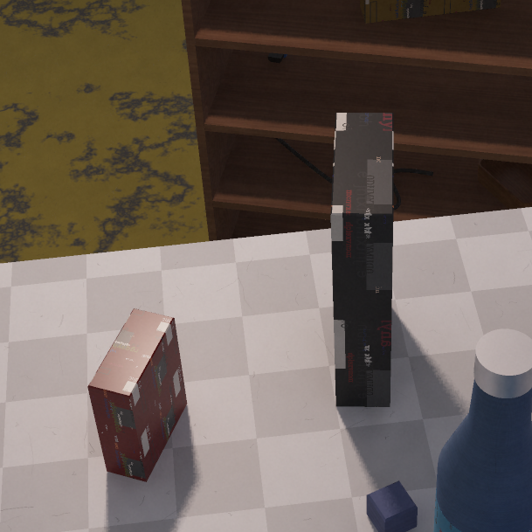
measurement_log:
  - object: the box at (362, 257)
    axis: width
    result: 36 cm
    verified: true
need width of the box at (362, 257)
I think there's been a mix-up: it looks like 36 millimeters, not 36 cm.
